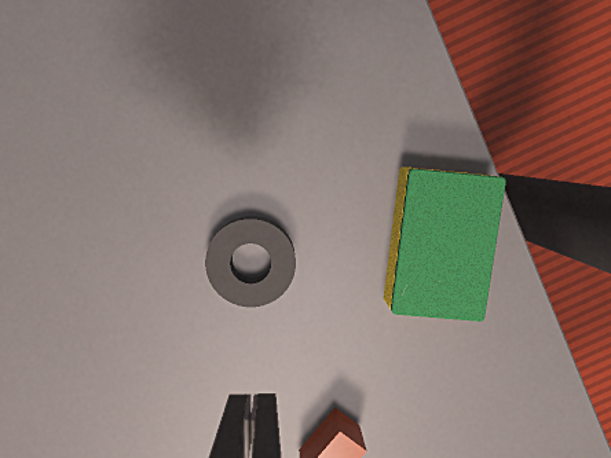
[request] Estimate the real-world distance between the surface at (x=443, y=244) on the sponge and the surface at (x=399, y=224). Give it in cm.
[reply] Approximately 3.5 centimeters.
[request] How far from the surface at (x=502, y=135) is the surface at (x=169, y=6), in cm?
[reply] It comes to 90.3 centimeters.
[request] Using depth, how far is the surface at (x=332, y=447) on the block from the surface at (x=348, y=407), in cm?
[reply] Straight line: 4.3 centimeters.
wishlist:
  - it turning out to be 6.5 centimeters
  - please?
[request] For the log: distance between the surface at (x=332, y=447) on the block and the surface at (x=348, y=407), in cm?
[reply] Roughly 4.3 centimeters.
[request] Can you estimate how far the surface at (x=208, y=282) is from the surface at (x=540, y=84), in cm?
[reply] Roughly 96.3 centimeters in a straight line.
